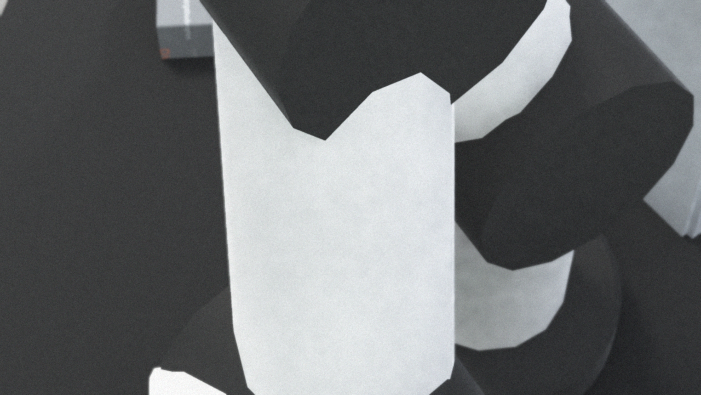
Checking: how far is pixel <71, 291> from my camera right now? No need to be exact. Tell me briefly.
Roughly 84 cm.
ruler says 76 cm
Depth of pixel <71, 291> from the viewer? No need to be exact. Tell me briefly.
The camera is 76 cm from pixel <71, 291>.
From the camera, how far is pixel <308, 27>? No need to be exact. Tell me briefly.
42 cm.
